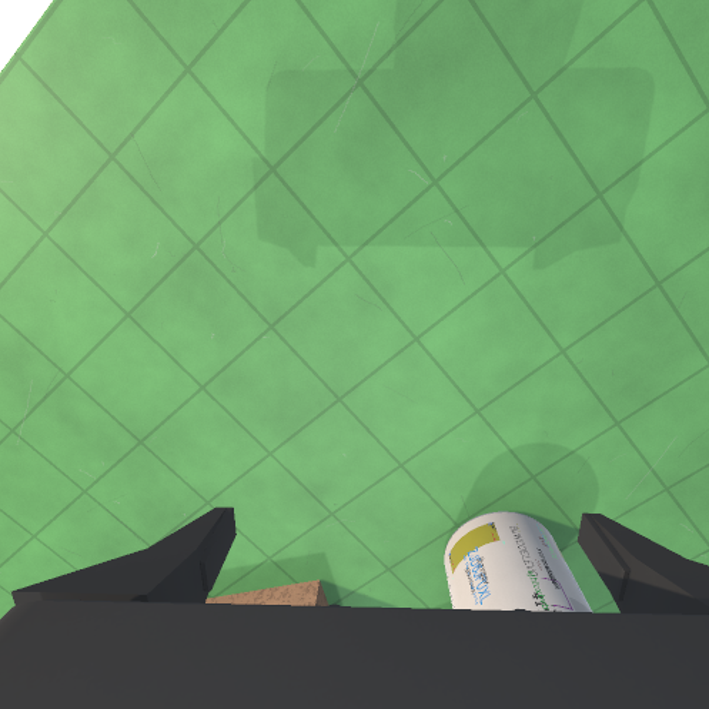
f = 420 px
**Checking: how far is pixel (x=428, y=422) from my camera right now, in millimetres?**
260 millimetres.

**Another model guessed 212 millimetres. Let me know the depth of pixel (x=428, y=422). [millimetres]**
260 millimetres.

